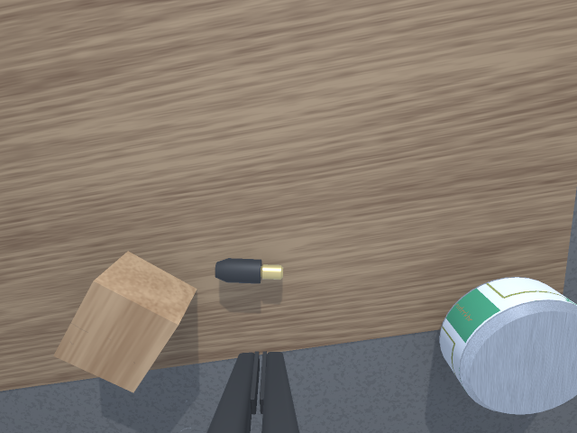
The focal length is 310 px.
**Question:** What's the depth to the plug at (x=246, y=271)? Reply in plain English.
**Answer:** Looks like 186 millimetres.

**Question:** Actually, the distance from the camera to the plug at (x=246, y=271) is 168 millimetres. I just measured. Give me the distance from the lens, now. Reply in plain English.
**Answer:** 168 millimetres, as you mentioned.

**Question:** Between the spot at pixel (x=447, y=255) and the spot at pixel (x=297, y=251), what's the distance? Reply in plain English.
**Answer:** 87 millimetres

